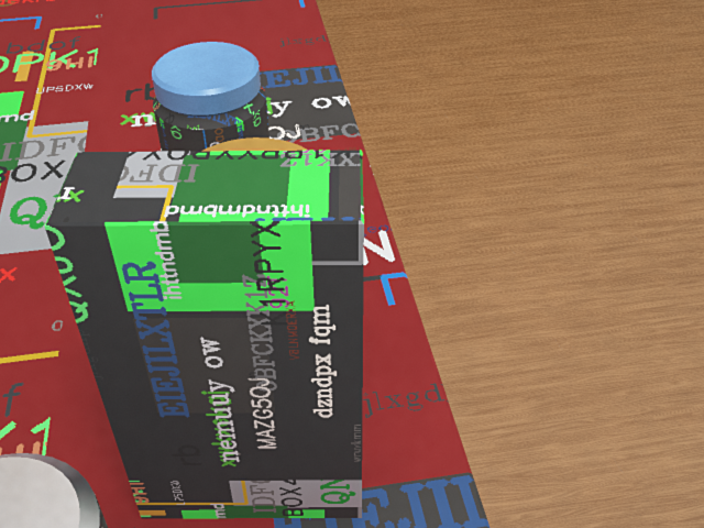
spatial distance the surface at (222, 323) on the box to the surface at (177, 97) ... 17 cm
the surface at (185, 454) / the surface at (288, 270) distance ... 11 cm
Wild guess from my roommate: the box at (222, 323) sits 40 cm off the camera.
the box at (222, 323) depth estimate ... 27 cm
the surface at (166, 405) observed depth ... 30 cm
